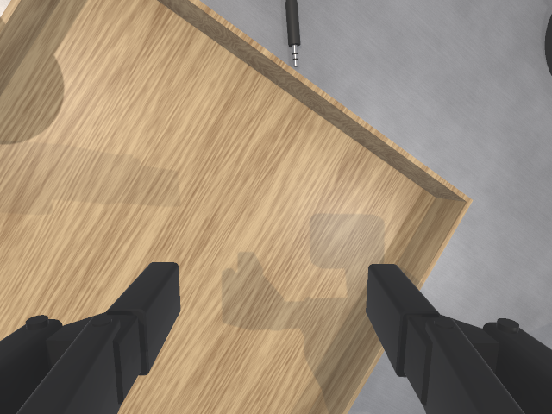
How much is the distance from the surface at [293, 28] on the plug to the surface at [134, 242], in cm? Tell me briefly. Around 17.4 centimeters, point to point.
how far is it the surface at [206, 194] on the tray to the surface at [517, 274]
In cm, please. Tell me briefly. About 26.9 centimeters.
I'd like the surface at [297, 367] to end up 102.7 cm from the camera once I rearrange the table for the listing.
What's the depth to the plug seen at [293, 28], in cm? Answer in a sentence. It's 24.9 centimeters away.
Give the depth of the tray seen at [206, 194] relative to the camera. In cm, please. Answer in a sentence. The tray seen at [206, 194] sits about 25.3 centimeters away.
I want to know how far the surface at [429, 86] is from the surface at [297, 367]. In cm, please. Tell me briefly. About 23.2 centimeters, straight-line.
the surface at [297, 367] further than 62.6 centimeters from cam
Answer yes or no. No
